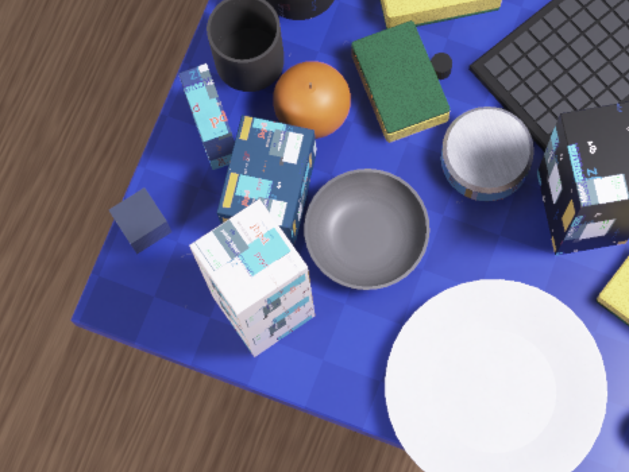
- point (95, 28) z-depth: 228 cm
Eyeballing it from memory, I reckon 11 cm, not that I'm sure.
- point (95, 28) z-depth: 228 cm
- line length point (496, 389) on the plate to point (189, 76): 40 cm
